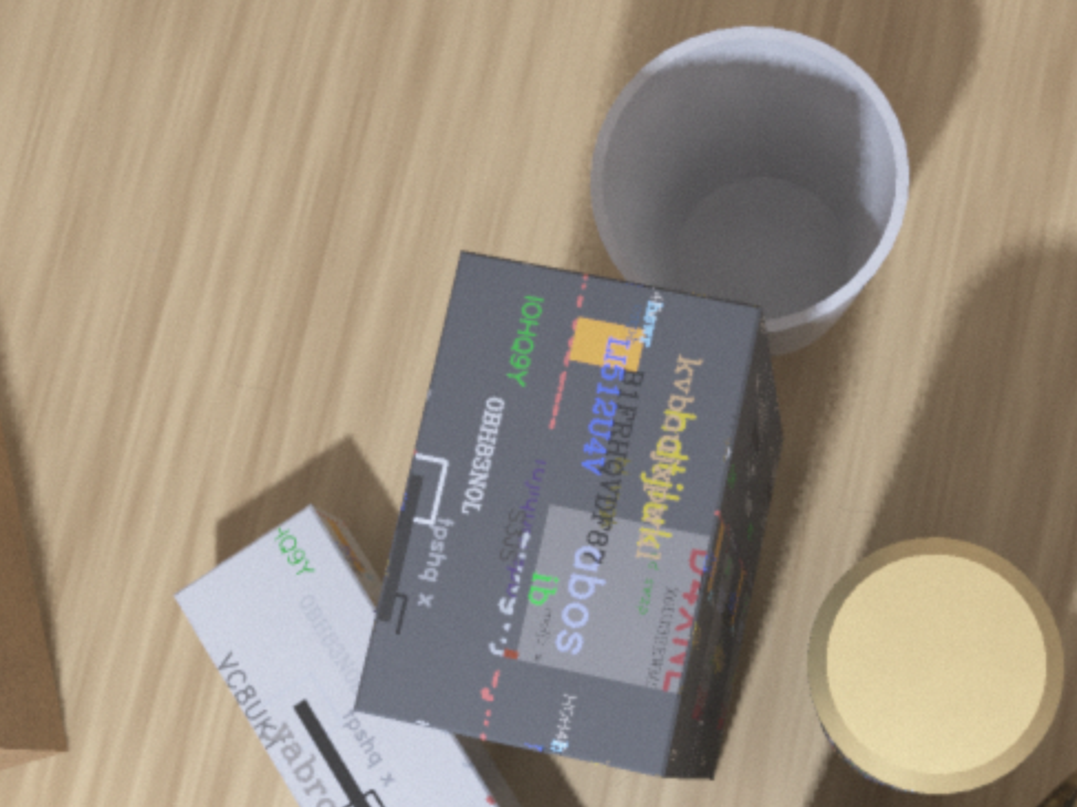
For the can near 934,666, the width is 52 millimetres.
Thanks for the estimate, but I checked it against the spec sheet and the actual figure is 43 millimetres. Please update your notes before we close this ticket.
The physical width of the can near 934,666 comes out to 43 millimetres.
